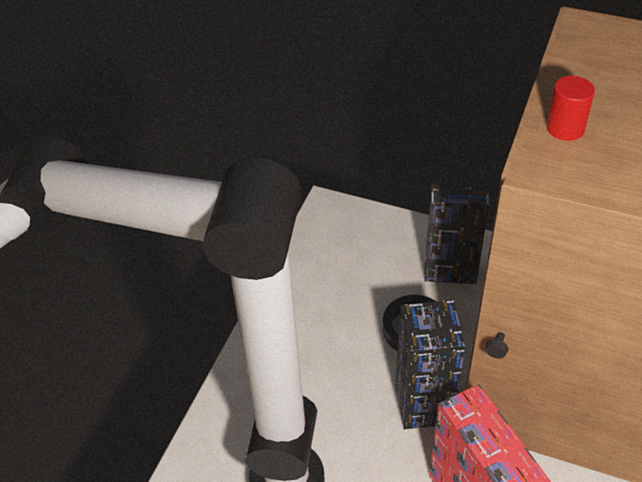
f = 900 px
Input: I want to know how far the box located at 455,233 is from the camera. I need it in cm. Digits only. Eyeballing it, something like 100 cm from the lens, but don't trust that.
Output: 137.9
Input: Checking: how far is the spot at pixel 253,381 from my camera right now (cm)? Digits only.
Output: 101.1
